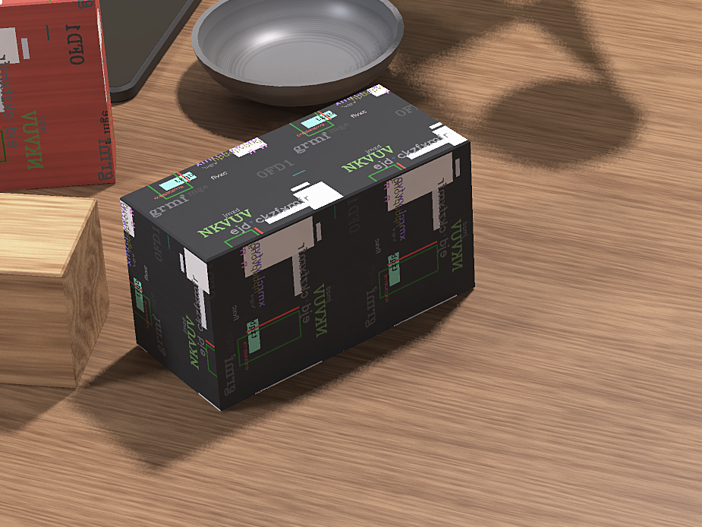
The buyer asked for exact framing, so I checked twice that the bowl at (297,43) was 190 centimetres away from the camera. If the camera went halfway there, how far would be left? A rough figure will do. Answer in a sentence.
Going by the figure you gave, it's 95 centimetres.

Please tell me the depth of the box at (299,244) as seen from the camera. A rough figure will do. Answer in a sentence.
It's 156 centimetres away.

